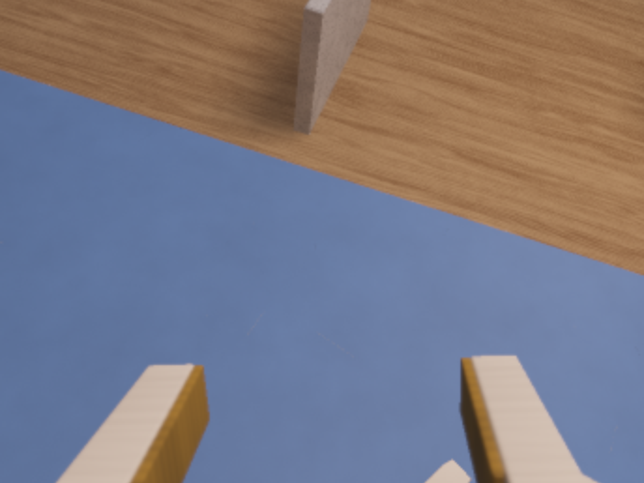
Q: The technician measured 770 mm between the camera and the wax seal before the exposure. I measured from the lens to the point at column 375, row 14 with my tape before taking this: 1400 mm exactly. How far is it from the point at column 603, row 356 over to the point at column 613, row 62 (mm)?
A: 1277
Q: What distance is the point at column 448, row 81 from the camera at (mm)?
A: 1288
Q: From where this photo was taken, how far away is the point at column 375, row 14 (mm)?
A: 1400
